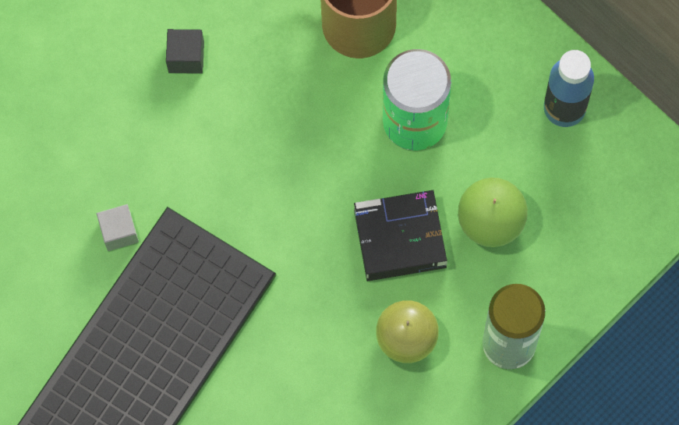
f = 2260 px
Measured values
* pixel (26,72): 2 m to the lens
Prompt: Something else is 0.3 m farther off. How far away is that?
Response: 2.3 m

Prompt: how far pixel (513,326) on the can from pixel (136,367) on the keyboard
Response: around 0.33 m

